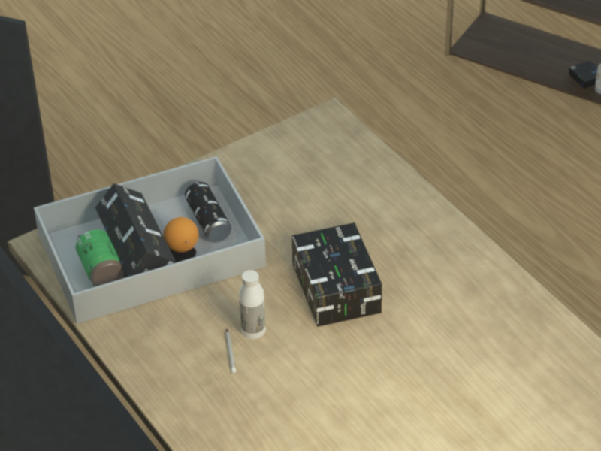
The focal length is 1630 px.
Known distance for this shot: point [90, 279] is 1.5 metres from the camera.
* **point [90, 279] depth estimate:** 1.5 metres
